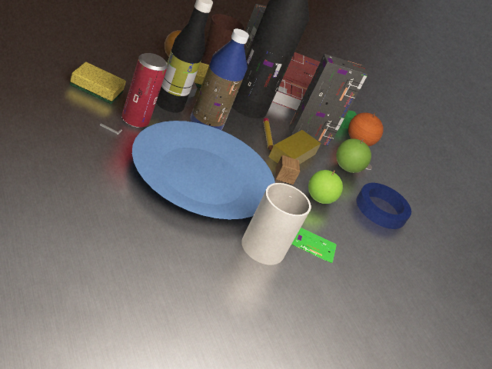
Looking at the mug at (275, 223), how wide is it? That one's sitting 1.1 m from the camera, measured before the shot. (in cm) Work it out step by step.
Distance = 110.0 cm (as stated)
Edge pixels: (254, 213), (296, 234)
Apparent span = √((296 - 254)² + (234 - 213)²) = 47 px
Focal length ≈ 650 px
Actual span = distance × apparent span / focal length = 110.0 × 47 / 650 = 8.0 cm
